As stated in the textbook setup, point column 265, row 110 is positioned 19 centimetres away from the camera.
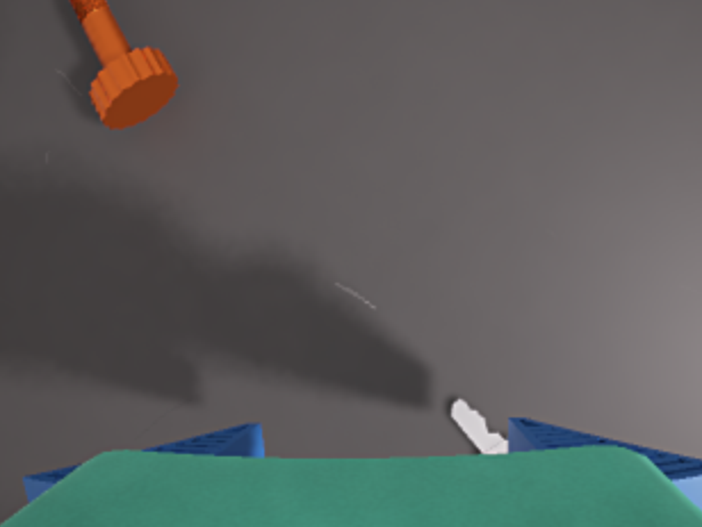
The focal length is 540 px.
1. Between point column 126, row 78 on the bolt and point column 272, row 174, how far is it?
6 centimetres.
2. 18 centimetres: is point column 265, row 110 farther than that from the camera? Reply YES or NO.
YES.
